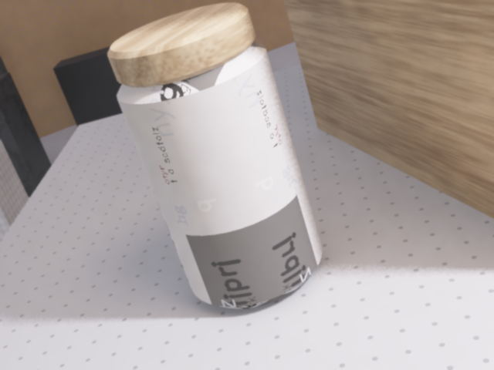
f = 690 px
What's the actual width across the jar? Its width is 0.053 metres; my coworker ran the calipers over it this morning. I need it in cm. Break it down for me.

Actual size = 5.3 cm (from the question)
So the width is 5.3 cm.
